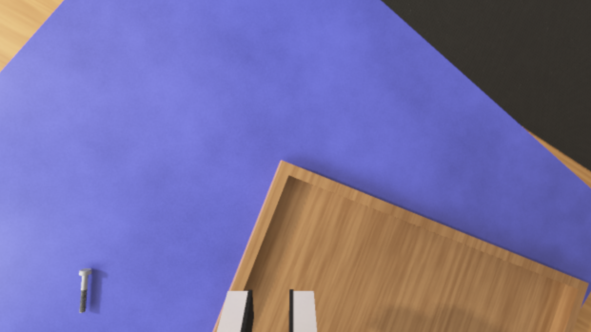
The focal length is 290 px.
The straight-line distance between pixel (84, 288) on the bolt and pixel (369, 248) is 0.17 m.
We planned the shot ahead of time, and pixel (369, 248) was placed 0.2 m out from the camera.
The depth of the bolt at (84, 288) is 0.17 m.
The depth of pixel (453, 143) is 0.21 m.
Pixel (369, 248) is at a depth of 0.2 m.
